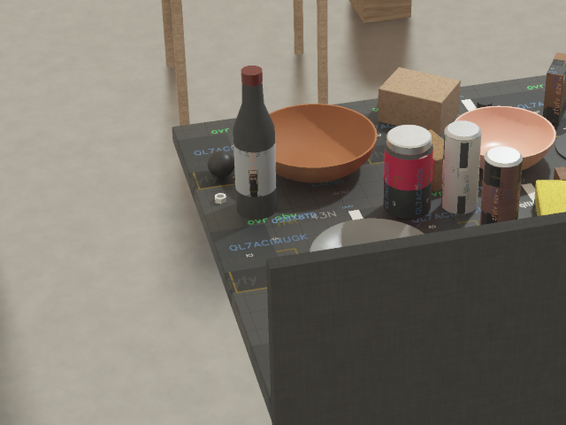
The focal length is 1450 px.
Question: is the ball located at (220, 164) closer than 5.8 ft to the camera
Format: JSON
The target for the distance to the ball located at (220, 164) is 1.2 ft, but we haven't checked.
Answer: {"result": false}

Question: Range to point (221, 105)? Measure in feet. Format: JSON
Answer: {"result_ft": 13.2}

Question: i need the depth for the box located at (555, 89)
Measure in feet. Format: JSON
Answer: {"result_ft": 7.6}

